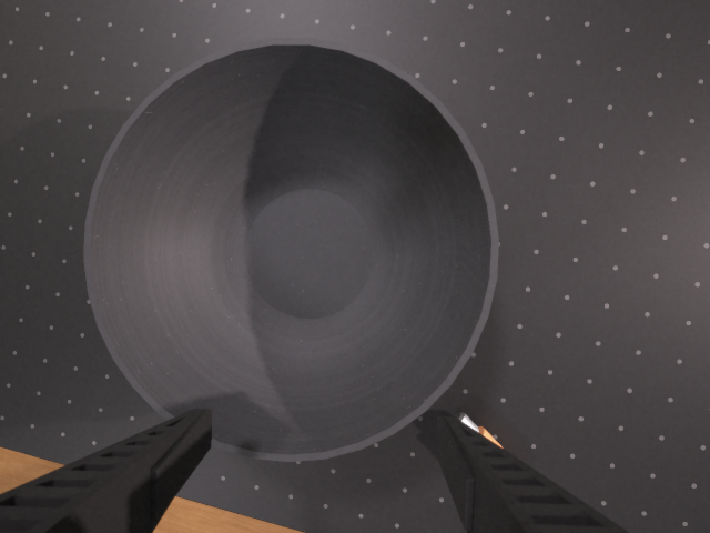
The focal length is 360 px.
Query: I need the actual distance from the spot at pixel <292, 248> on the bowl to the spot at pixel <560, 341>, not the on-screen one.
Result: It comes to 15.7cm.
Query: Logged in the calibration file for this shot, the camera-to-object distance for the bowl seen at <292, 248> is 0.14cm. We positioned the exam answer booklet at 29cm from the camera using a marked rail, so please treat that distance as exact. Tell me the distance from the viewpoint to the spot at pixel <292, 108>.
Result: It's about 18.2cm away.
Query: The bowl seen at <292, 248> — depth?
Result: 0.14cm can't be right. It looks like about 20.8cm.
